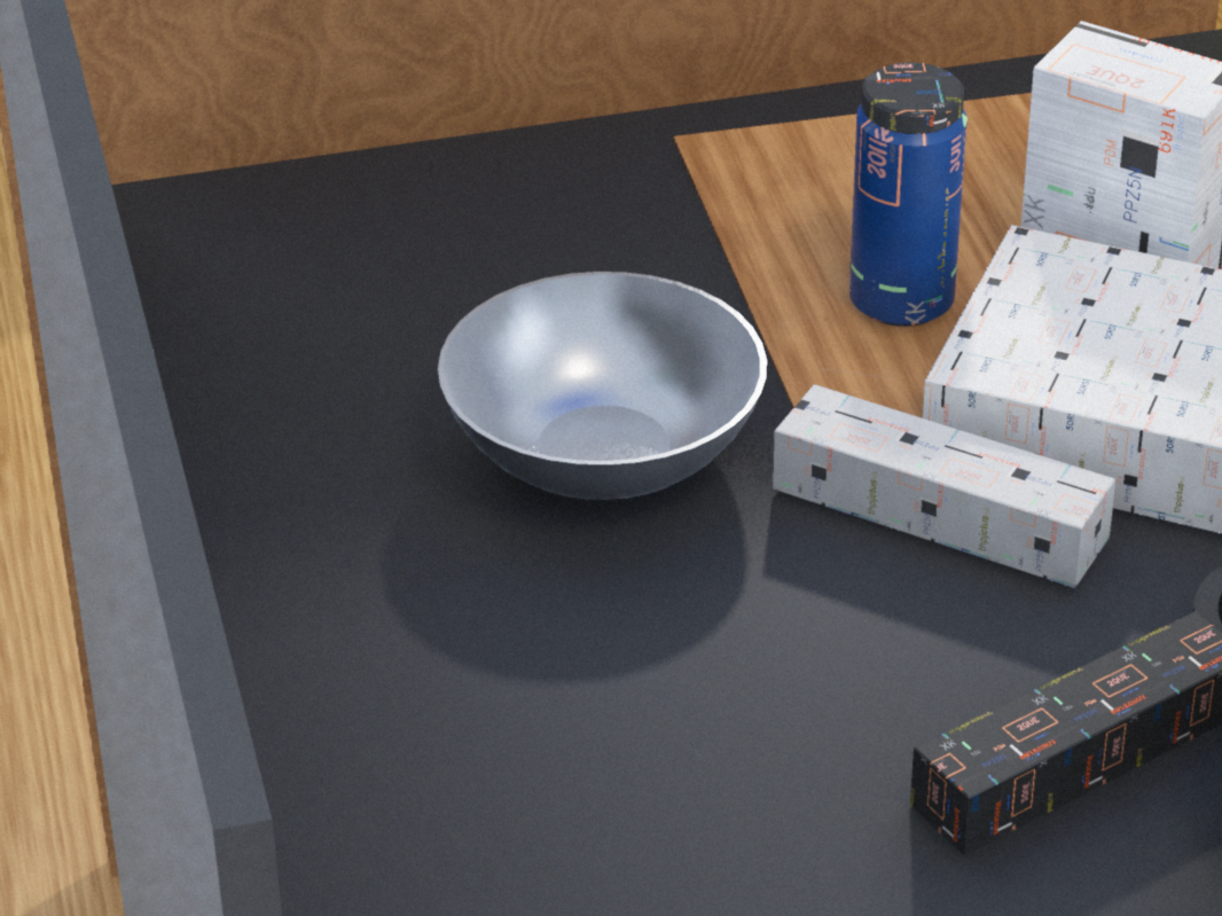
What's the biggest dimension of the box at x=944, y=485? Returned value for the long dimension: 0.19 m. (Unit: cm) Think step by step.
True span ≈ 19.0 cm (from the question)
No estimate is needed, so the answer is 19.0 cm.
